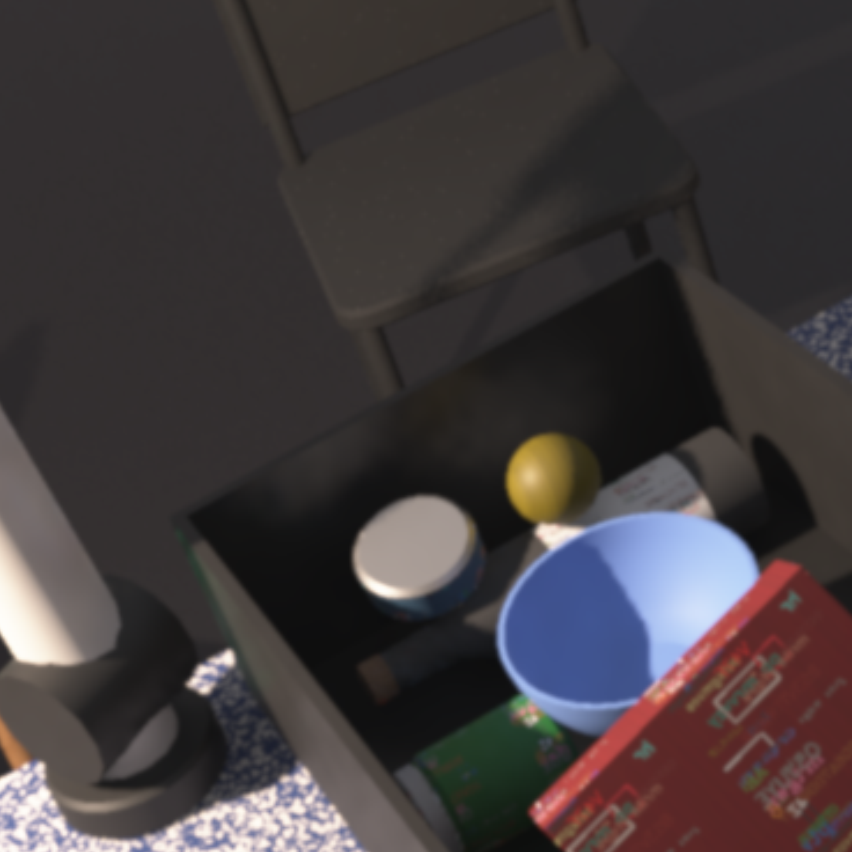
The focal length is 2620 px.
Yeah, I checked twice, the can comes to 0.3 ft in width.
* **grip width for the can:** 0.3 ft.
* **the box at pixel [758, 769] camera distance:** 5.2 ft.
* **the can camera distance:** 6.3 ft.
